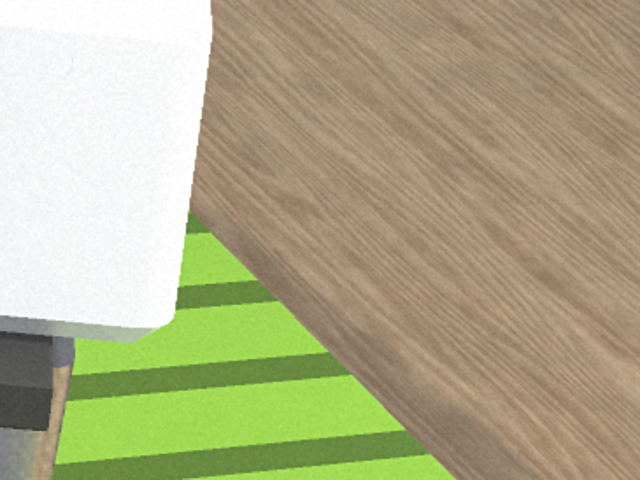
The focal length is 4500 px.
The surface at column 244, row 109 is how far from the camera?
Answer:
361 centimetres
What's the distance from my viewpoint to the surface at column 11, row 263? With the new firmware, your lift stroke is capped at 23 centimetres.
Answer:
48.8 centimetres
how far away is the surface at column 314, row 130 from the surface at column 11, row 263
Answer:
309.1 centimetres
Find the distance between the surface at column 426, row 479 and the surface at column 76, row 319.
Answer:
71.2 centimetres
